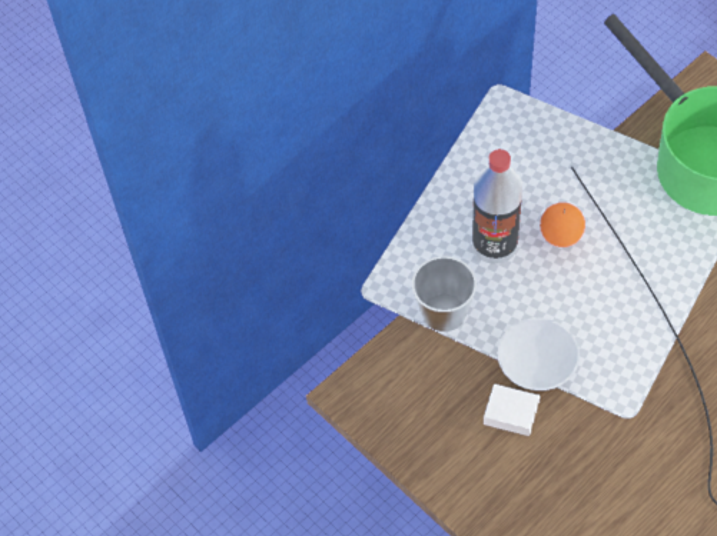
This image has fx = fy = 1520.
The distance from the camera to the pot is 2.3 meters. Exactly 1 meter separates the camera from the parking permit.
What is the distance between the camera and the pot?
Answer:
2.3 meters
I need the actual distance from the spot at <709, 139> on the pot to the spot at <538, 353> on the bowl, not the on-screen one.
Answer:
0.5 meters
